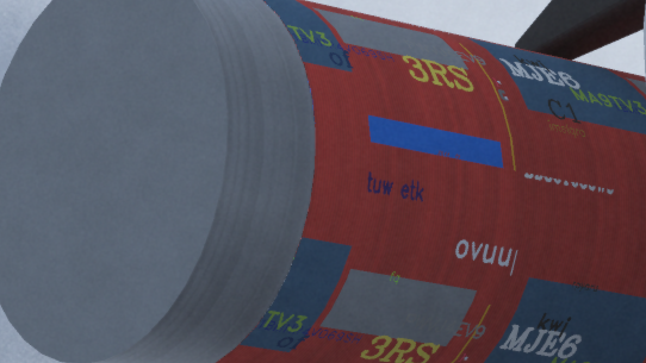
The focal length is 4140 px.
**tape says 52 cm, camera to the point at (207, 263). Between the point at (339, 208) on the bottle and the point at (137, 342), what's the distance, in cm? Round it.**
It comes to 3 cm.

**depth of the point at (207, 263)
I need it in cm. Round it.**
No need to estimate: it's 52 cm.

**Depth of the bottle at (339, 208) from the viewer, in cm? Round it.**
Depth: 53 cm.

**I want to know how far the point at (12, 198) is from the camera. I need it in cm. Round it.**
55 cm.

